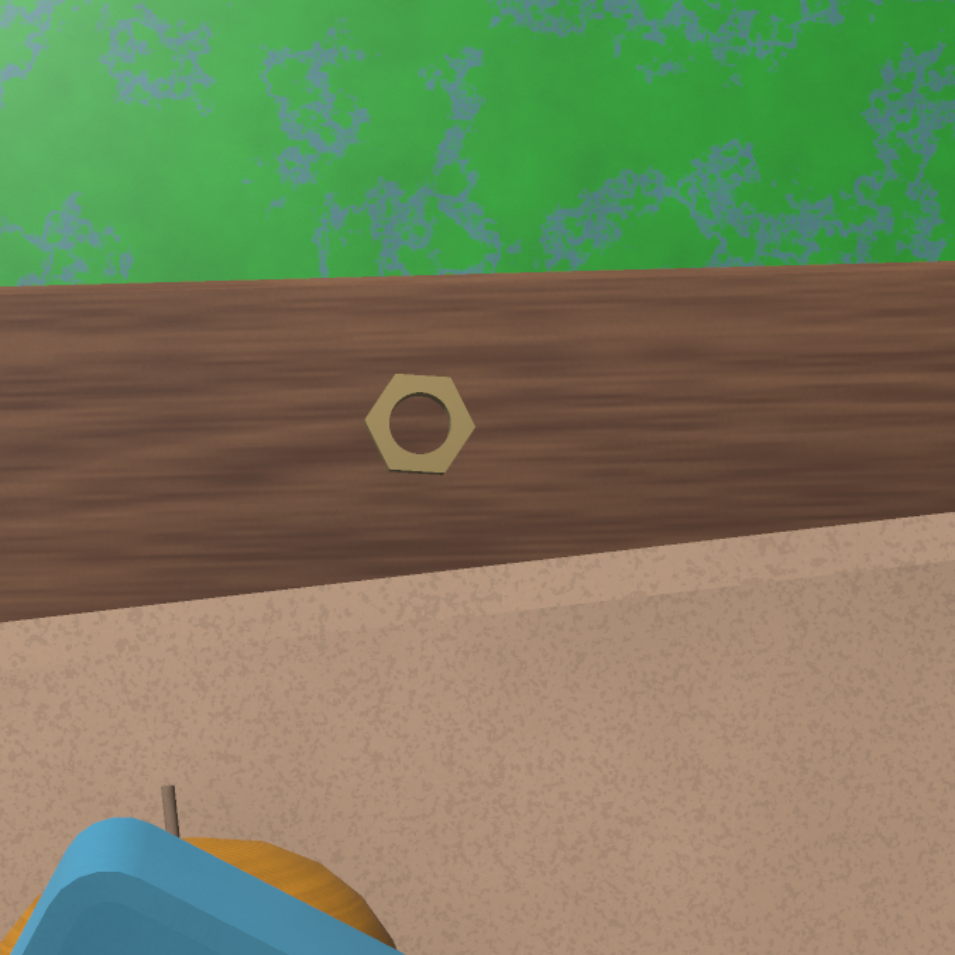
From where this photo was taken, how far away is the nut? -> 479 millimetres
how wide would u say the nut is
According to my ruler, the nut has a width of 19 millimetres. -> 19 millimetres
